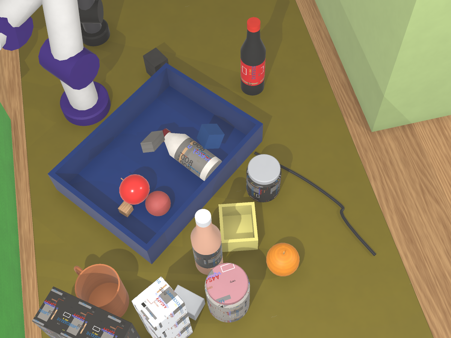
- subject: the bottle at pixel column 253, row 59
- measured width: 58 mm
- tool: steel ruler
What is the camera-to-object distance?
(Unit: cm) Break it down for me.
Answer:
Actual size ~ 5.8 cm (your figure)
Edges: (240, 56), (265, 56)
Size in the image = 265 - 240 = 25 px
Focal length ~ 590 px
Depth = focal length * actual size / size in the image = 590 * 5.8 / 25 = 136.9 cm
